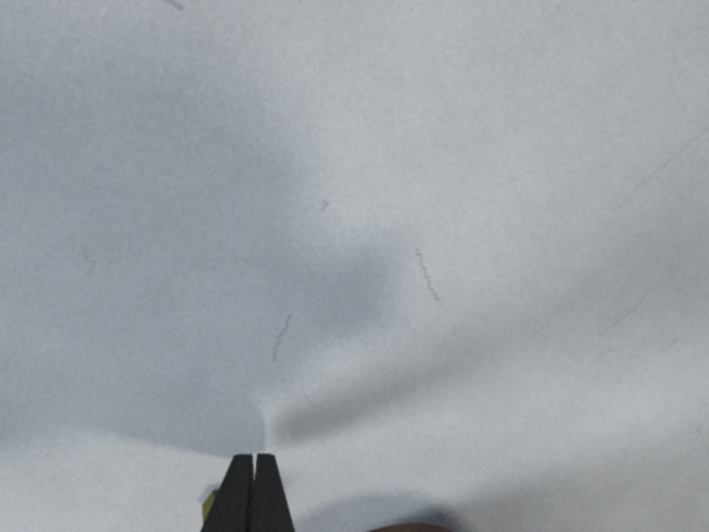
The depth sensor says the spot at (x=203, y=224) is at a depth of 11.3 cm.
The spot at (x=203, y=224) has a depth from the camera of 11.3 cm.
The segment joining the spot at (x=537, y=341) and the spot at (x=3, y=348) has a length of 12.5 cm.
